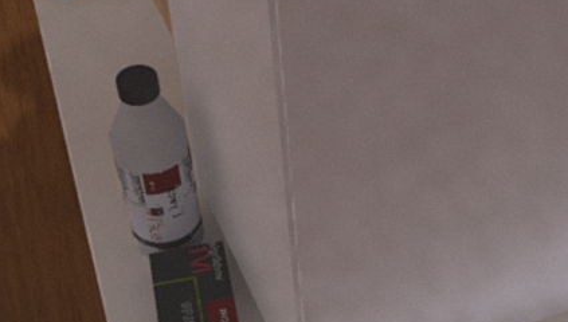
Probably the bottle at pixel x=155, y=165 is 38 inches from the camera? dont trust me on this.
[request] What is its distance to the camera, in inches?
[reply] The depth is 33.4 inches.
